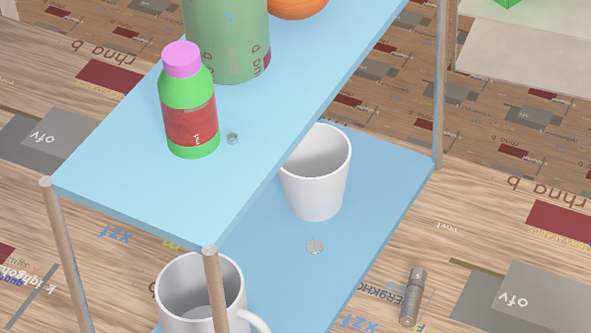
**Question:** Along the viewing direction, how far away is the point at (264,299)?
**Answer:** I'd say 133 cm.

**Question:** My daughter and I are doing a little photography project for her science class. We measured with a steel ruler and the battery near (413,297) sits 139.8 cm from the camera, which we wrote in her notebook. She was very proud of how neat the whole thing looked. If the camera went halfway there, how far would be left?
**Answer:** That comes to 69.9 cm.

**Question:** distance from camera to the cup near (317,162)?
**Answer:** The camera is 151 cm from the cup near (317,162).

